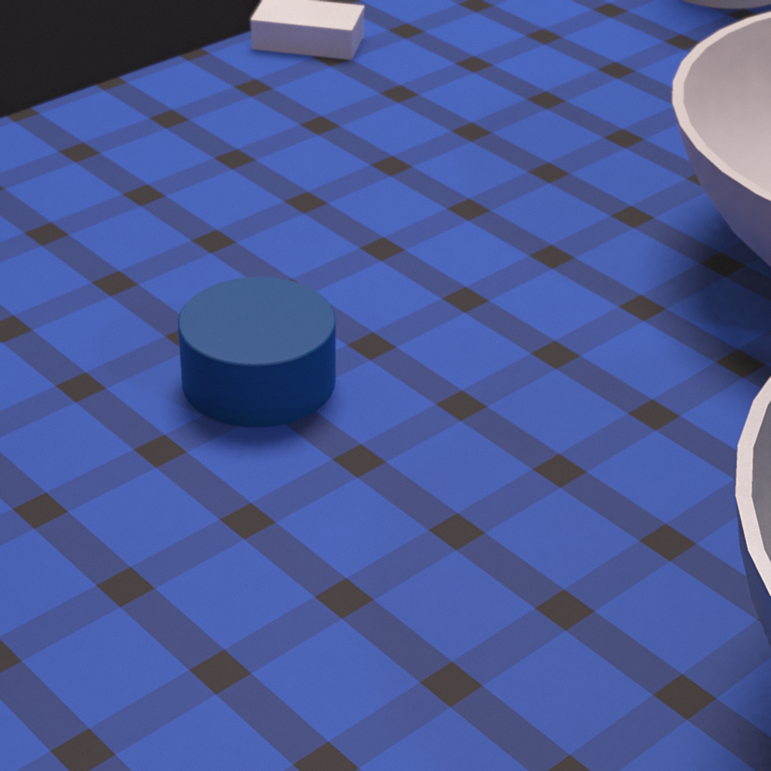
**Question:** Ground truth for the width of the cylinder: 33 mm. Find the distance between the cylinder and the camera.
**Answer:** Approximately 369 mm

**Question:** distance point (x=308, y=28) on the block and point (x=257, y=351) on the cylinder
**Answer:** Approximately 175 mm

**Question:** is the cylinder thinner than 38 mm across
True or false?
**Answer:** True

